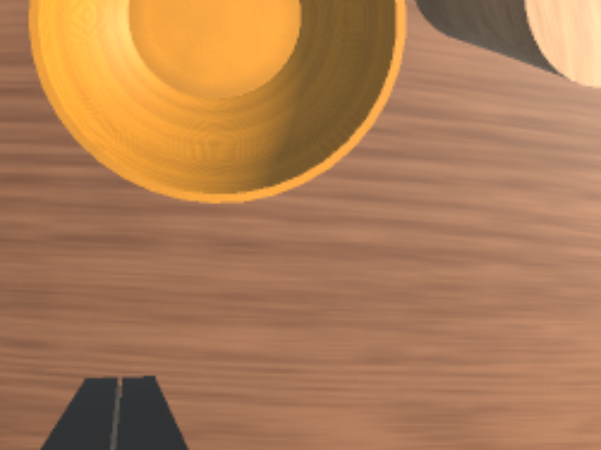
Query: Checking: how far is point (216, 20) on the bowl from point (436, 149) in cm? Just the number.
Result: 9.8
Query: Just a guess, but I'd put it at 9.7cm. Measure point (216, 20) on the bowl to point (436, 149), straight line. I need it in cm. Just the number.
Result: 9.8
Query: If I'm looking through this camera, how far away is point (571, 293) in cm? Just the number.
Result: 29.3
